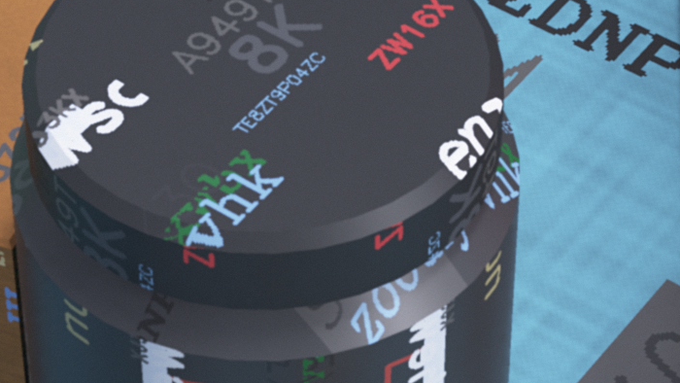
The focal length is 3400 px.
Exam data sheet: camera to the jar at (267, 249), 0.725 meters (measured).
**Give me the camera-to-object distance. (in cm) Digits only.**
72.5

